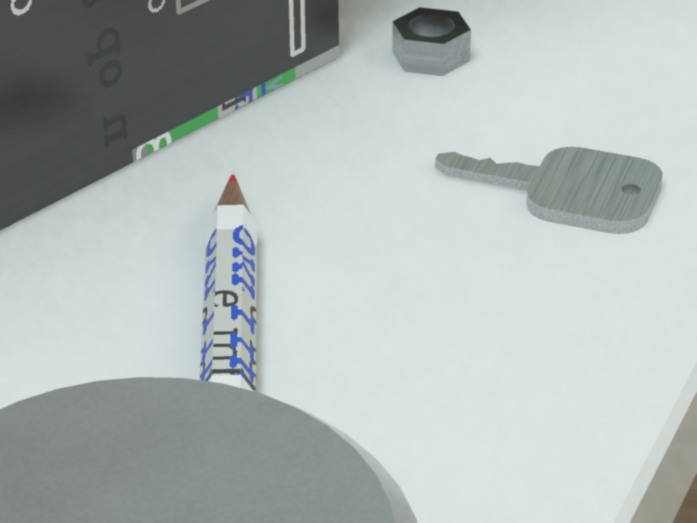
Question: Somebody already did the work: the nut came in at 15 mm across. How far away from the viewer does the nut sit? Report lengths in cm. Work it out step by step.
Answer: Physical size ≈ 1.5 cm, as given
Edge pixels: (392, 40), (470, 43)
Apparent size = sqrt((470 - 392)^2 + (43 - 40)^2) = 78 px
Focal length ≈ 2080 px
Depth = focal length * physical size / apparent size = 2080 * 1.5 / 78 = 40.0 cm
